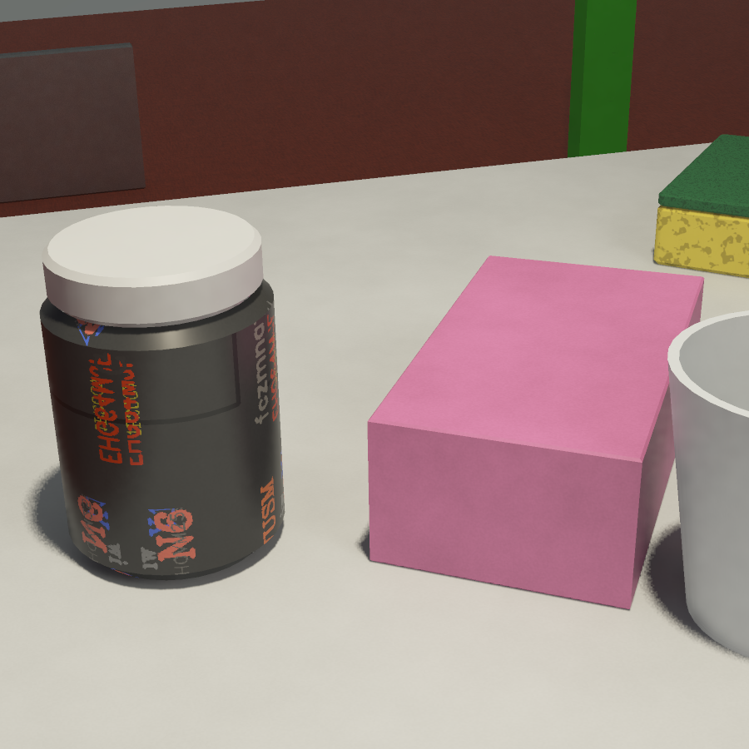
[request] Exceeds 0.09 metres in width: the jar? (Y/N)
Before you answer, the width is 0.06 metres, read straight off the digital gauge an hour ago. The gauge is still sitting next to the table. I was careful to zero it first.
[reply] N
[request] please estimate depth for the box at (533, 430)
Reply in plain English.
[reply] The range from the camera to the box at (533, 430) is 0.34 metres.
